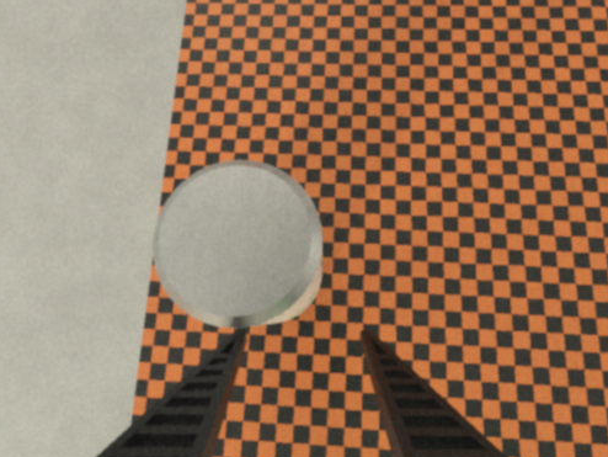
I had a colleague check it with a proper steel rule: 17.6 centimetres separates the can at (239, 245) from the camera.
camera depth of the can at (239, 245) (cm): 17.6
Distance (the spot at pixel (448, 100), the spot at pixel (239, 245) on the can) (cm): 25.2
